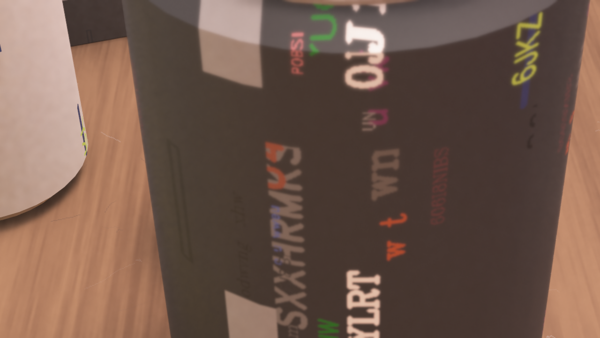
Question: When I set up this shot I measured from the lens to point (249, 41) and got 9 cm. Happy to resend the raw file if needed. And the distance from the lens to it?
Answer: 9 cm.

